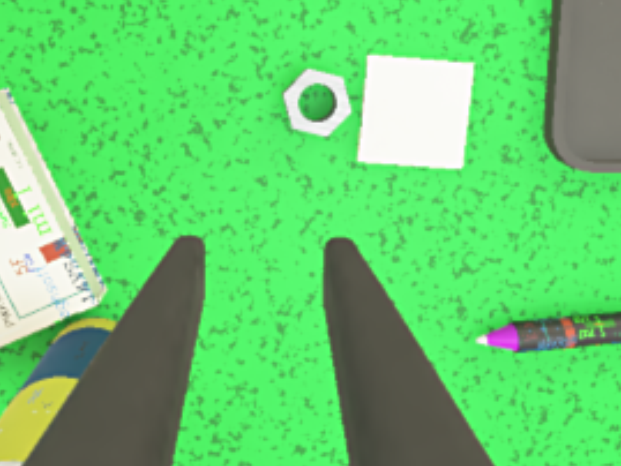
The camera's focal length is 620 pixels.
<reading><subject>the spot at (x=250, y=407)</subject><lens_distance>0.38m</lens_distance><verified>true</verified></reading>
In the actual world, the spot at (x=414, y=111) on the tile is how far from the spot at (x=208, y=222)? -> approximately 0.13m
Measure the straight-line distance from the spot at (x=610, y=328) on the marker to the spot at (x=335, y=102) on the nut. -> approximately 0.204m
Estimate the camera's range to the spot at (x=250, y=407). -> 0.38m
